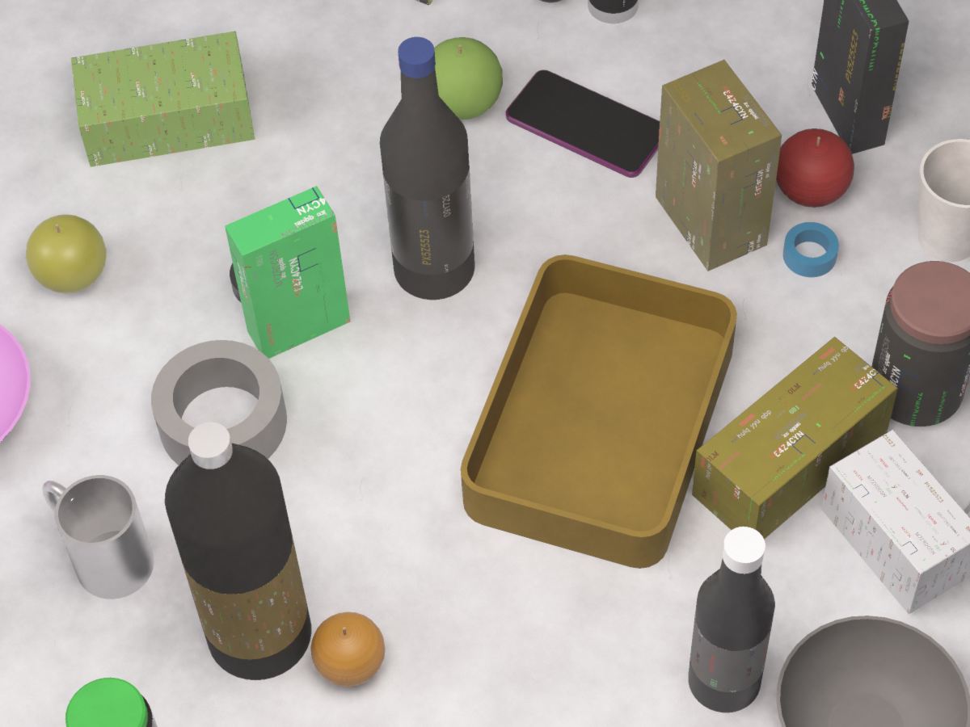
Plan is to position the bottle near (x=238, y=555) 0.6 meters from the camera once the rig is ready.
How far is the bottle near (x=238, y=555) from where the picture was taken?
roughly 1.61 meters
